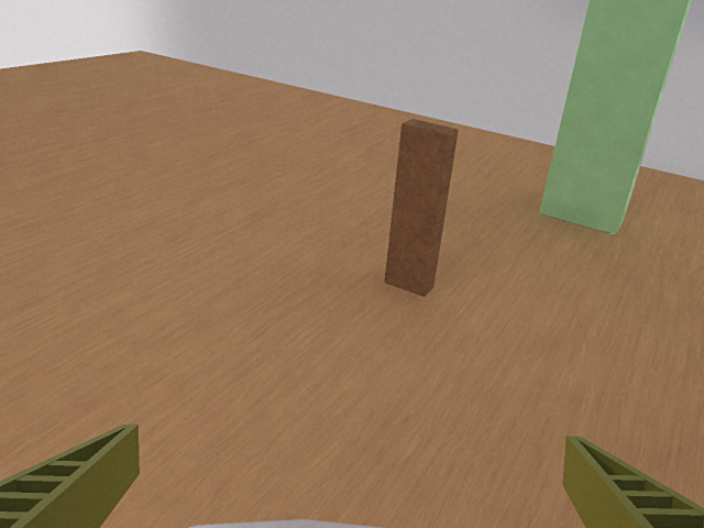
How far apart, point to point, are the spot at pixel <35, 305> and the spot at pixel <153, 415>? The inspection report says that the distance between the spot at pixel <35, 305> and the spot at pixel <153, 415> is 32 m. That 32 m doesn't fit this picture. I'd estimate 0.73 m.
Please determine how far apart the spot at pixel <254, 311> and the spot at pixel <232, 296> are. 0.13 m.
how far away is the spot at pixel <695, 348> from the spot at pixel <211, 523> 1.77 m.
